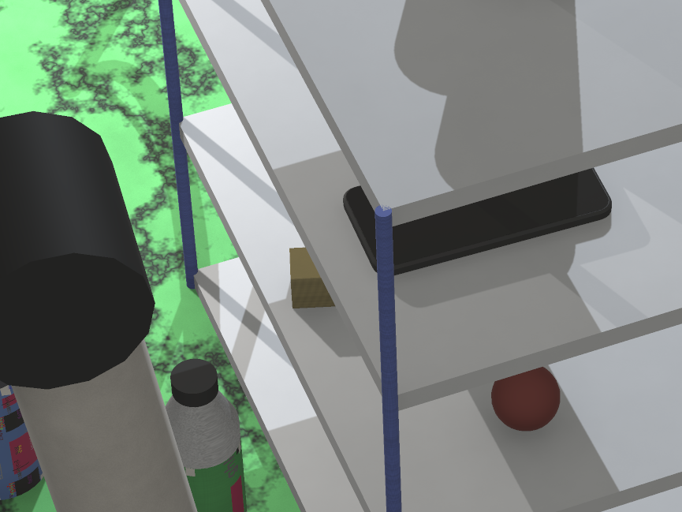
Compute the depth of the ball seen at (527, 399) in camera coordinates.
Somewhere near 2.02 m.
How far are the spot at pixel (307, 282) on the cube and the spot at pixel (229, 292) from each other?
I'd say 0.24 m.
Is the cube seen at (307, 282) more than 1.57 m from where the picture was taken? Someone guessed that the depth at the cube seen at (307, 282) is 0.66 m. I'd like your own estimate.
yes
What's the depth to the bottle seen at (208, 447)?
Roughly 2.12 m from the viewpoint.
